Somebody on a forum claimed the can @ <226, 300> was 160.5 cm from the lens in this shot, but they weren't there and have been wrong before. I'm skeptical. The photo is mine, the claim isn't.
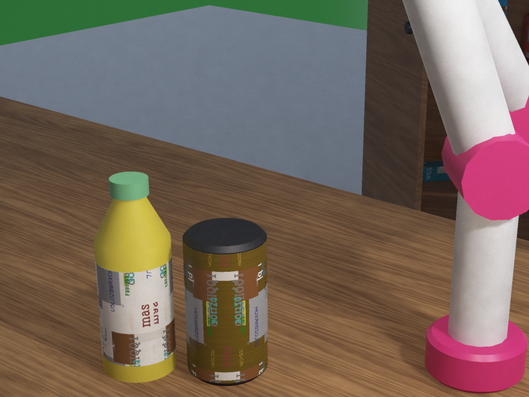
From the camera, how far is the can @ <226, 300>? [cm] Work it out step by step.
Real span ≈ 13.4 cm
Edges: (224, 217), (225, 385)
Span in pixels = √((225 - 224)² + (385 - 217)²) = 168 px
Focal length ≈ 1010 px
Distance from the camera = focal length × real span / span in pixels = 1010 × 13.4 / 168 = 80.6 cm
